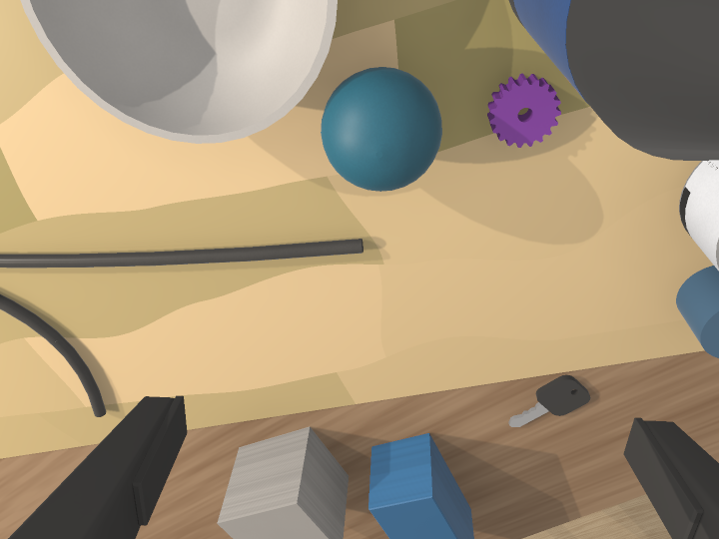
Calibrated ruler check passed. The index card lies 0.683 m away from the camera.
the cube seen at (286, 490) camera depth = 0.297 m
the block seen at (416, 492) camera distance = 0.295 m
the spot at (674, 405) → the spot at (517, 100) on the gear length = 0.196 m
